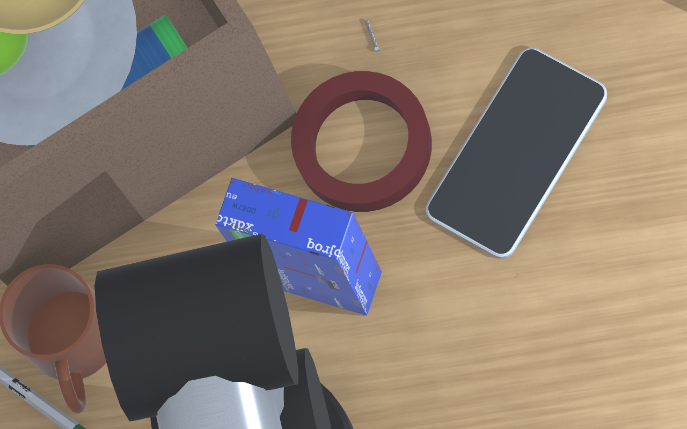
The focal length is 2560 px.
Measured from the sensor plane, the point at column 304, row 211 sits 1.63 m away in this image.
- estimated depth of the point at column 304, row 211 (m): 1.63
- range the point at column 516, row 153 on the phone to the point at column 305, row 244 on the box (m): 0.22
